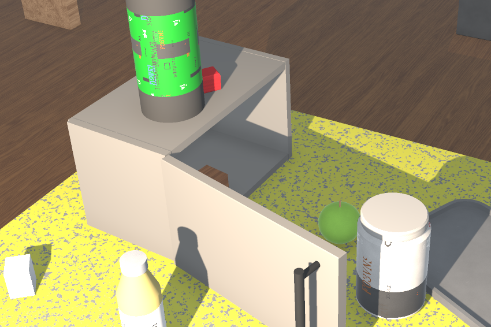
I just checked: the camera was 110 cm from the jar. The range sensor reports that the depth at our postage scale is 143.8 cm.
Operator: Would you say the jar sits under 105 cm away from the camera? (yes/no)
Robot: No.
